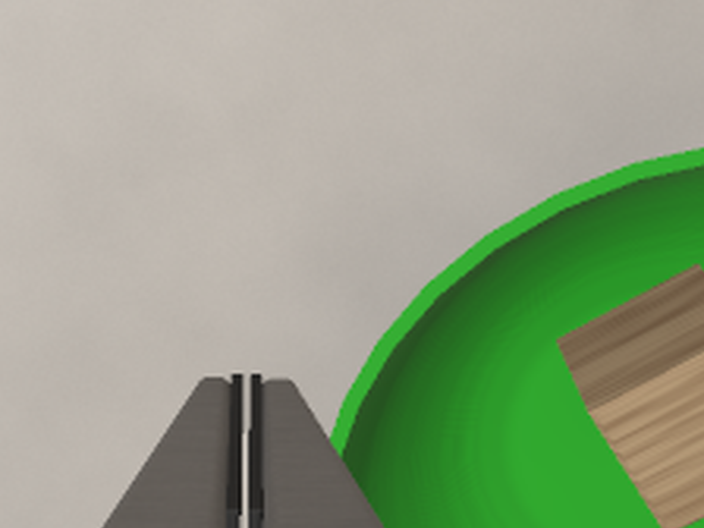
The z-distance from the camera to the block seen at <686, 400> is 21.2 centimetres.
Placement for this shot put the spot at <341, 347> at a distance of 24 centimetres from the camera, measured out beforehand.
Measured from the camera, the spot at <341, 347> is 24 centimetres away.
